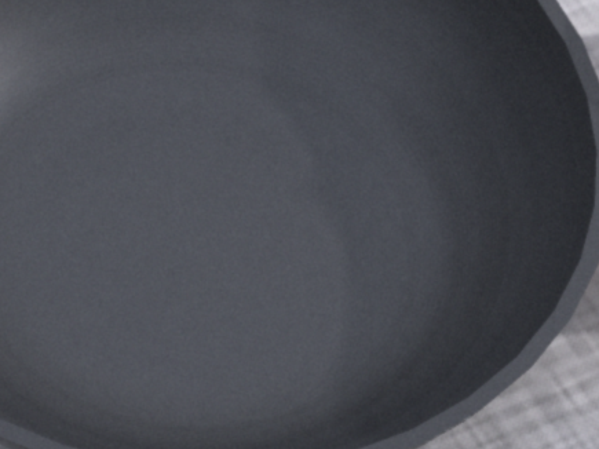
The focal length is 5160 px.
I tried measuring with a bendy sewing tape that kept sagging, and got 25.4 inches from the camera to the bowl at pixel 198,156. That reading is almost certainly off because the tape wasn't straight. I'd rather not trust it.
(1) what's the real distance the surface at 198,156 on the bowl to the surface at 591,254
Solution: Close to 3.1 inches.
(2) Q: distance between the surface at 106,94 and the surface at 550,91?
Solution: Estimated: 3.1 inches.
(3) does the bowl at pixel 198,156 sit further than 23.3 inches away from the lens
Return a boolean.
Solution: True
